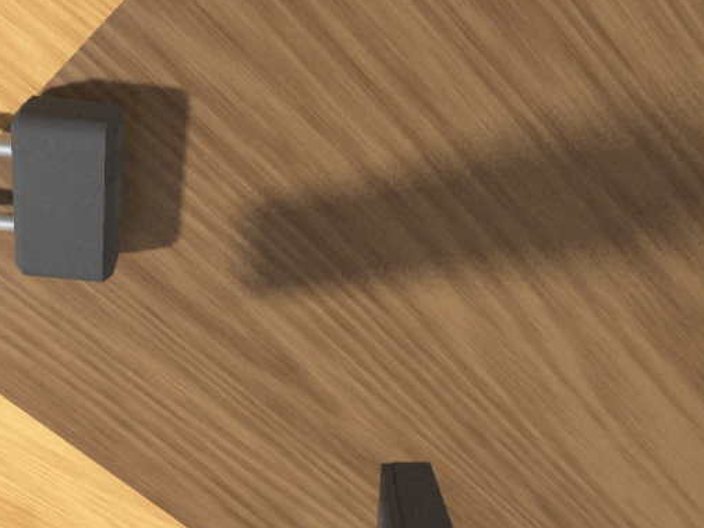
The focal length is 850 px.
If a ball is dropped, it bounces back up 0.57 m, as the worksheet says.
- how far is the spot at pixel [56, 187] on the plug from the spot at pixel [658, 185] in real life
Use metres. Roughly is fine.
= 0.14
